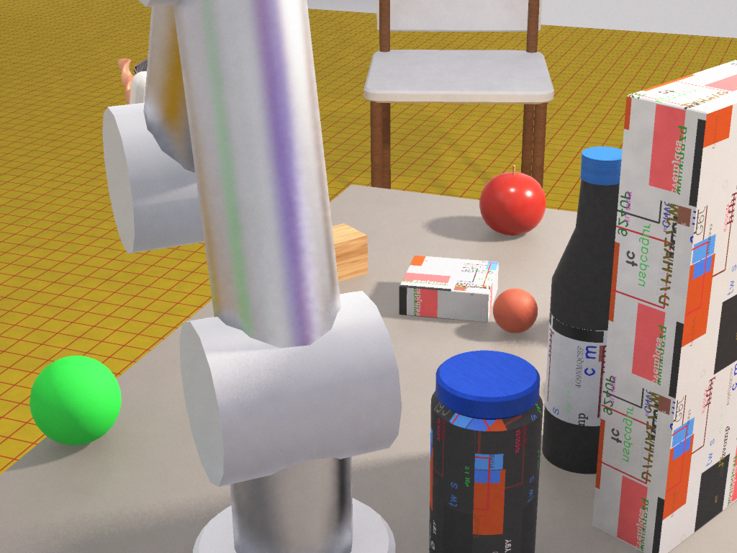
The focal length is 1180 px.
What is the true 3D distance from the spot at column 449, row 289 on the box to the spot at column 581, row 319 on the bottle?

Roughly 28.1cm.

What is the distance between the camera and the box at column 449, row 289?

Roughly 107cm.

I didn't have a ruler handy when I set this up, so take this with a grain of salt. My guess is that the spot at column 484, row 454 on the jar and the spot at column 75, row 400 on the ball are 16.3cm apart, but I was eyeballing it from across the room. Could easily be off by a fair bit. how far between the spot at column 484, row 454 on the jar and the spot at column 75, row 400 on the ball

Roughly 32.6cm.

